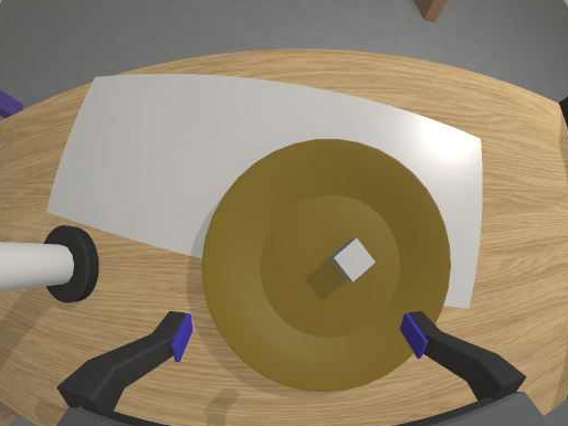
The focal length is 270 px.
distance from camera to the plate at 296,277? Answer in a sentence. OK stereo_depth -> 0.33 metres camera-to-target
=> The camera is 0.33 metres from the plate at 296,277.
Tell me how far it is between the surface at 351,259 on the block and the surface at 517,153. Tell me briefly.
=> 0.414 metres
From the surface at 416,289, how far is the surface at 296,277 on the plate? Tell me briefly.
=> Straight line: 0.163 metres.
